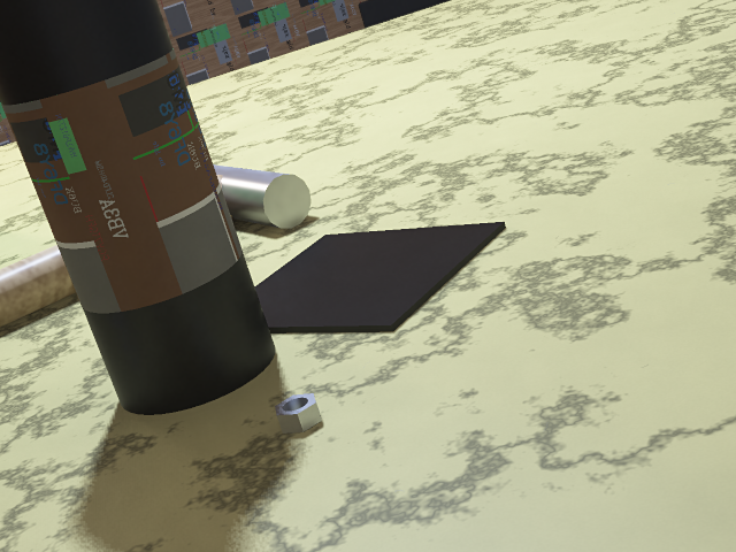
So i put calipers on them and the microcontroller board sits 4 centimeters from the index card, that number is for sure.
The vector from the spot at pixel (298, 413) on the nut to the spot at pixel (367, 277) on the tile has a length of 11.9 centimeters.
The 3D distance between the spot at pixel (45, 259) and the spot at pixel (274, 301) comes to 14.5 centimeters.
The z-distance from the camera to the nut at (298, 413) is 36.6 centimeters.
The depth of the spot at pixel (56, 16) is 36.6 centimeters.
